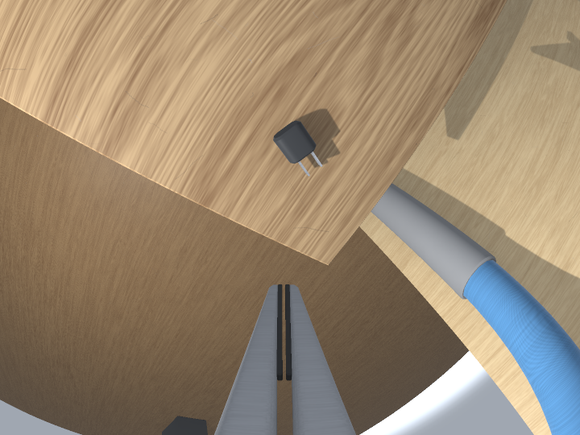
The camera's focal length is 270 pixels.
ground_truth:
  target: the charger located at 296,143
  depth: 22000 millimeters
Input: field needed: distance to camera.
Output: That 22000 millimeters doesn't fit this picture. I'd estimate 194 millimeters.
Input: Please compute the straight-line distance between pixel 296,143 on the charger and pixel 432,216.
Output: 388 millimeters
